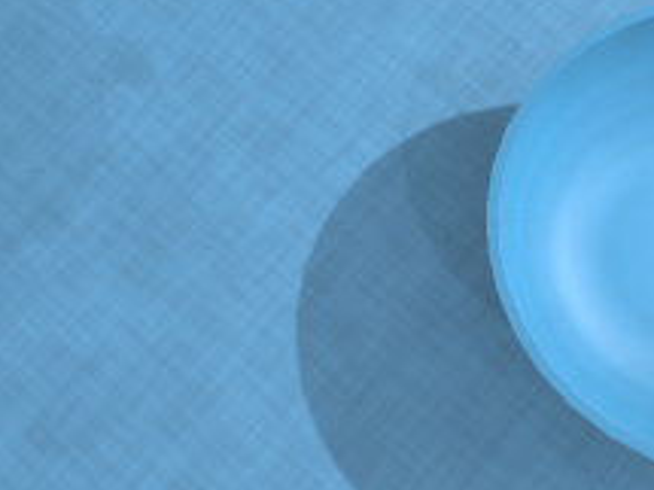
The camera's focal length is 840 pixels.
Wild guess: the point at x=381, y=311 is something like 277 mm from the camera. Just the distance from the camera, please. 257 mm
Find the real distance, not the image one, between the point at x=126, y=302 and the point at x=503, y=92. 136 mm
